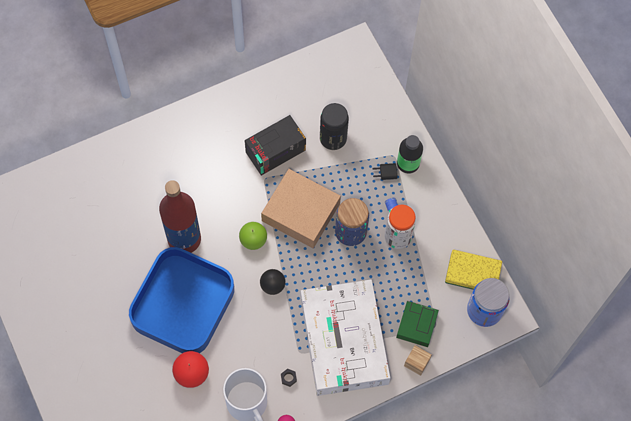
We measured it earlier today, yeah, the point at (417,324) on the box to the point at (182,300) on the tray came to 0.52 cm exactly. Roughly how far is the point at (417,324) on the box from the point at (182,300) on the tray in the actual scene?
0.52 cm can't be right. It looks like about 0.52 m.
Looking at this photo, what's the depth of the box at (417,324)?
About 2.75 m.
